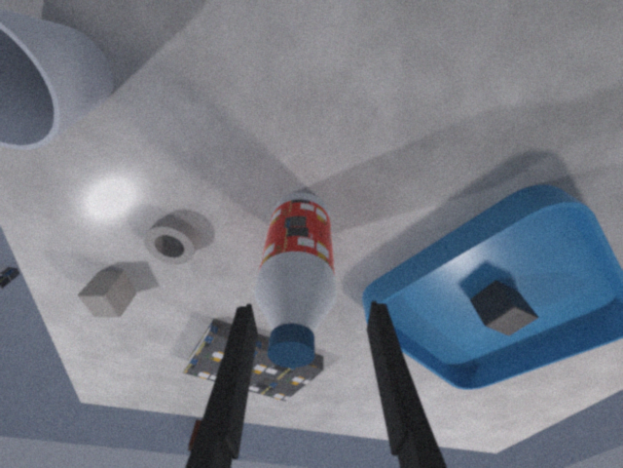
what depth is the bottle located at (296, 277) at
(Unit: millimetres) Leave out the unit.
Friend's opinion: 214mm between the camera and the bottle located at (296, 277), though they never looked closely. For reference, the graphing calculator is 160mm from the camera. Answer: 193
